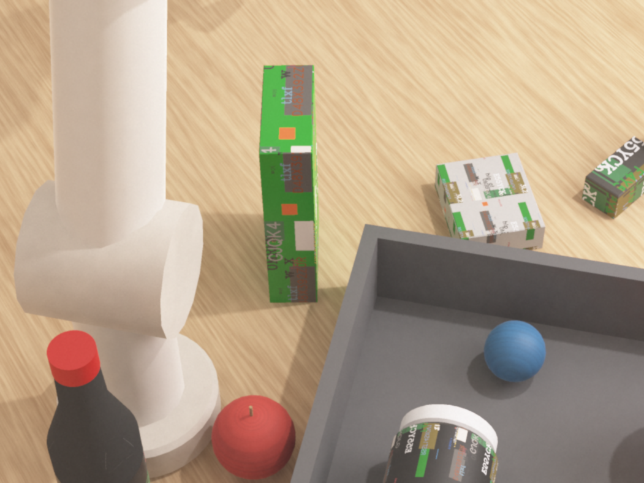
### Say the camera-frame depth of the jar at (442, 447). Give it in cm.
100.5 centimetres.

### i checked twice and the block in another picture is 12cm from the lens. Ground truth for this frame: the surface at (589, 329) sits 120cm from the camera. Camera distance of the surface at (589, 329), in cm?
120 centimetres.

